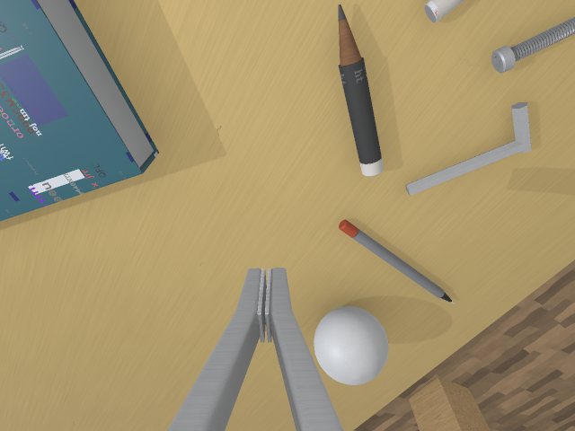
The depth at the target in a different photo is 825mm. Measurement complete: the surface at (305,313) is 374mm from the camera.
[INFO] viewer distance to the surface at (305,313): 374mm.
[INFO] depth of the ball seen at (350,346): 311mm.
